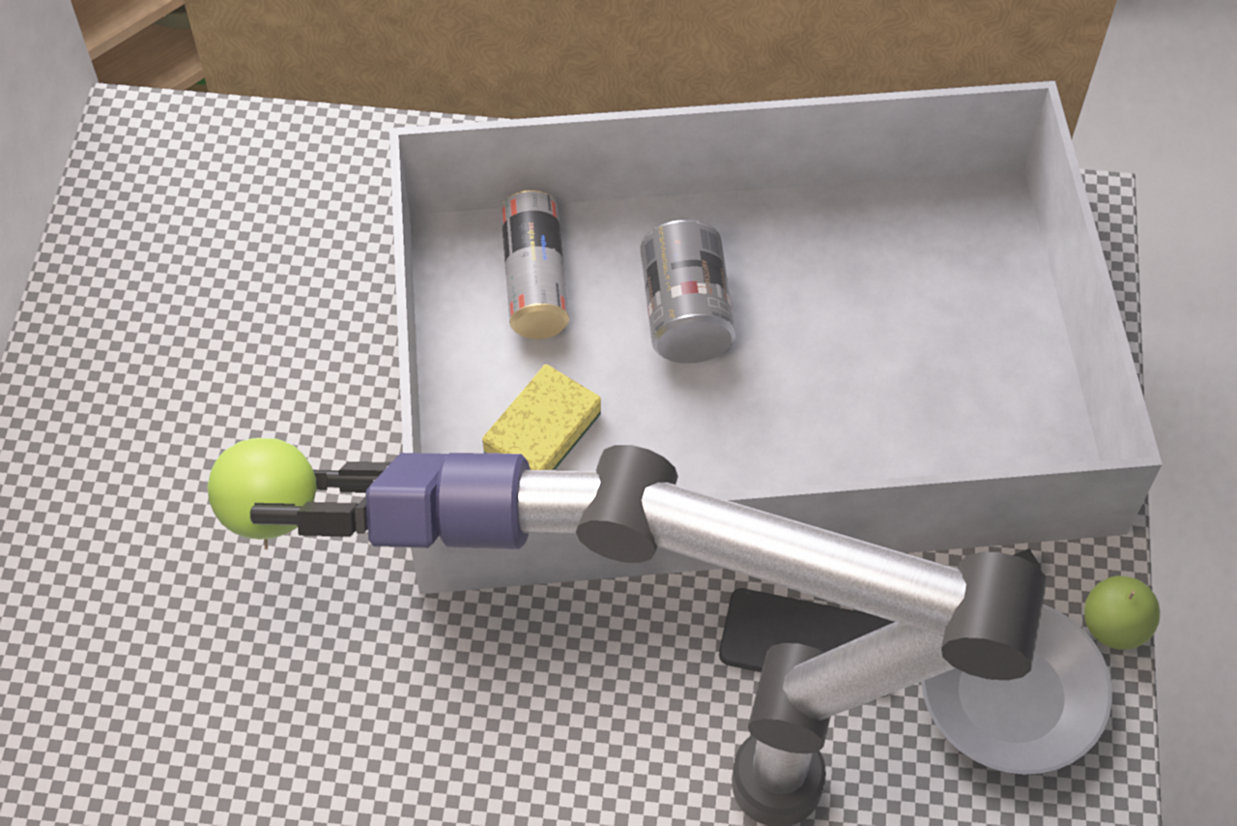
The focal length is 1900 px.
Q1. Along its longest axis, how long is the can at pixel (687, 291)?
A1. 0.4 feet

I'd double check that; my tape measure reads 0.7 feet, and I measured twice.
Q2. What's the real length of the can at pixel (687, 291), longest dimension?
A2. 0.7 feet

